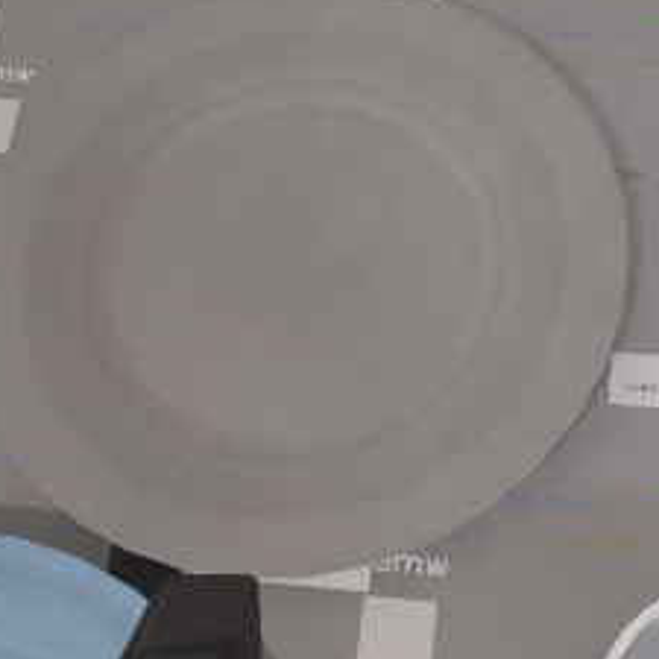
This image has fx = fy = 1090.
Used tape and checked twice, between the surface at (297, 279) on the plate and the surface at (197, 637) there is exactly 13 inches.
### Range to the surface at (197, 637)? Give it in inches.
4 inches

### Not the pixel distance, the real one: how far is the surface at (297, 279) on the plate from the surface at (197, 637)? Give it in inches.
13 inches

